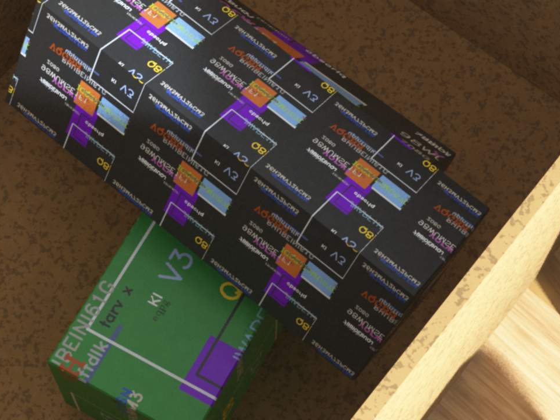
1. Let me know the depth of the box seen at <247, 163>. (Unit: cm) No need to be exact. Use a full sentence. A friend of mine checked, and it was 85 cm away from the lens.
Along the camera's viewing axis, the box seen at <247, 163> is 85 cm out.
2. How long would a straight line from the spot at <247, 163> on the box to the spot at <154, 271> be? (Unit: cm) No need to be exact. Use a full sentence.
A string stretched from the spot at <247, 163> on the box to the spot at <154, 271> would measure 13 cm.
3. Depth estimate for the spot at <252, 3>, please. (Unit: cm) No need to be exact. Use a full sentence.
The camera is separated from the spot at <252, 3> by 114 cm.
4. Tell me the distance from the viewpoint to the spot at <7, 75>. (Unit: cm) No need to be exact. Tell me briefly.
The depth at the spot at <7, 75> is 111 cm.
